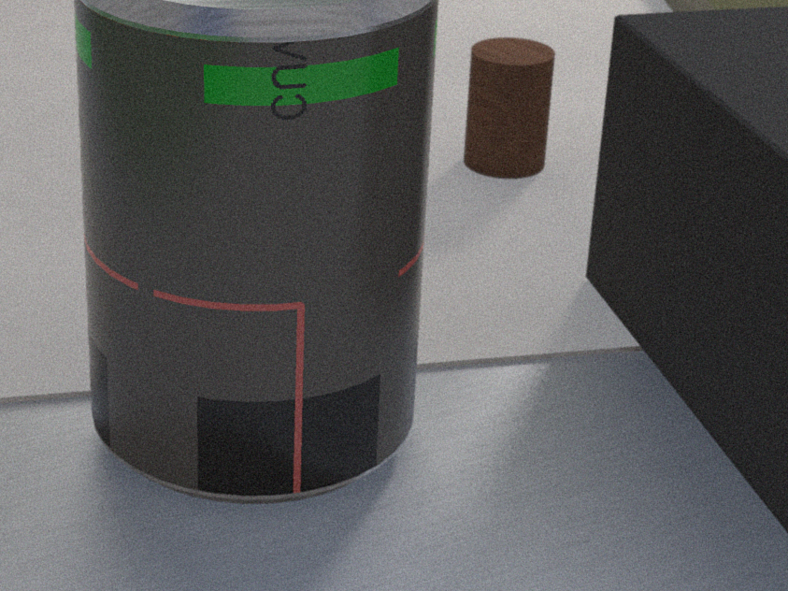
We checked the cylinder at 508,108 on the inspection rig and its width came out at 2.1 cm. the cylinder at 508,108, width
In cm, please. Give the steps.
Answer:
Physical size ≈ 2.1 cm (from the question)
Answer: 2.1 cm
